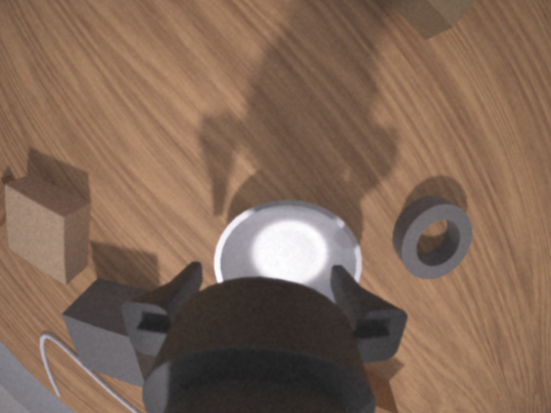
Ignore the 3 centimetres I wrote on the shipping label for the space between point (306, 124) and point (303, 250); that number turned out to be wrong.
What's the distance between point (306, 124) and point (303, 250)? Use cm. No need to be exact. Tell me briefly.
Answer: approx 8 centimetres
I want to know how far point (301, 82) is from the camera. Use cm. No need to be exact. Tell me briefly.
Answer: About 15 centimetres from the camera.
